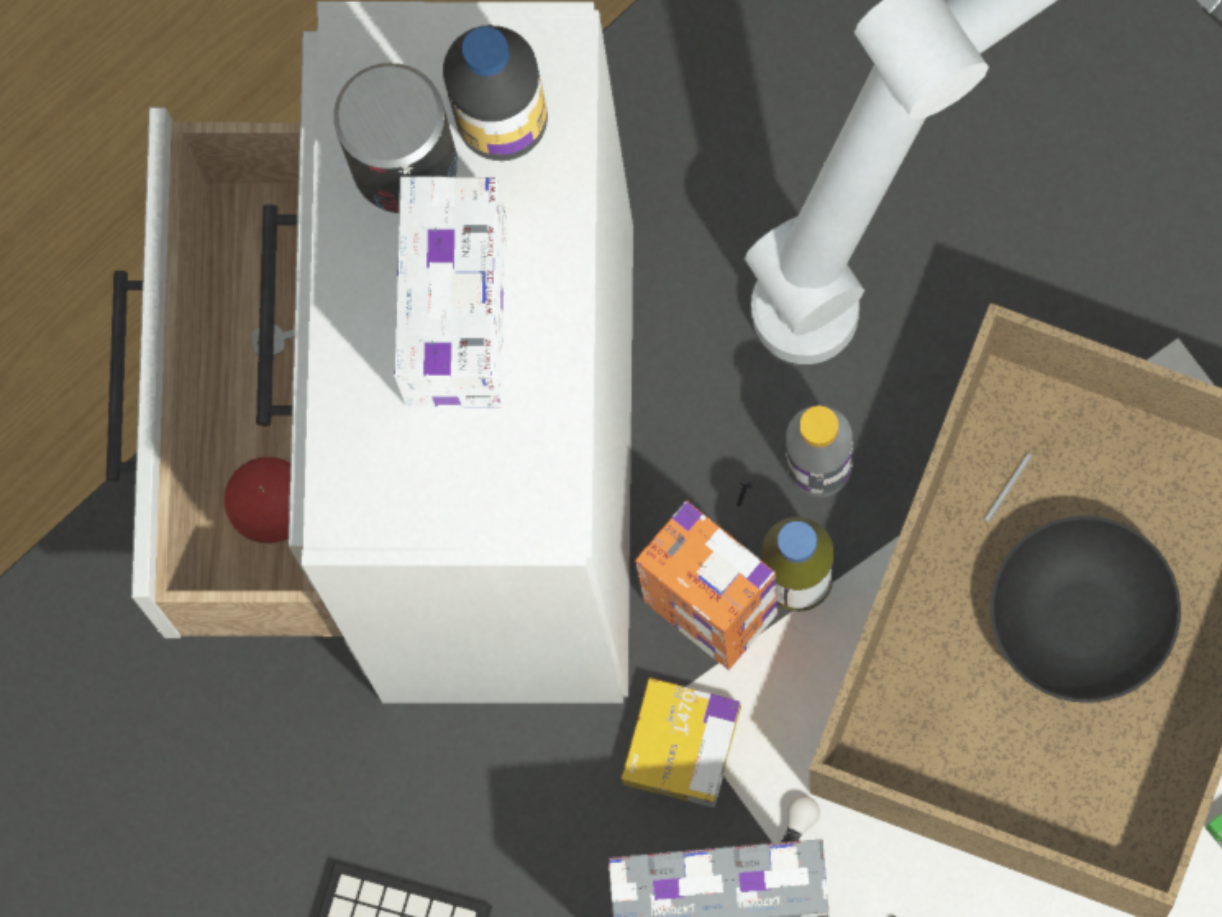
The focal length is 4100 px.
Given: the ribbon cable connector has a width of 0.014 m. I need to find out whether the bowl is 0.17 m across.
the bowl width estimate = 0.15 m
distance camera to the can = 2.74 m
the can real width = 0.07 m
